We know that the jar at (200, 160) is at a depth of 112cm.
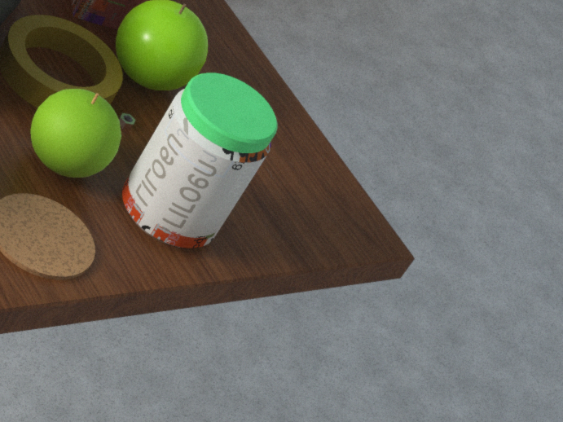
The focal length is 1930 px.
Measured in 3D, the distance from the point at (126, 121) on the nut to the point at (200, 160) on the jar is 12cm.
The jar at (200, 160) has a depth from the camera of 112cm.
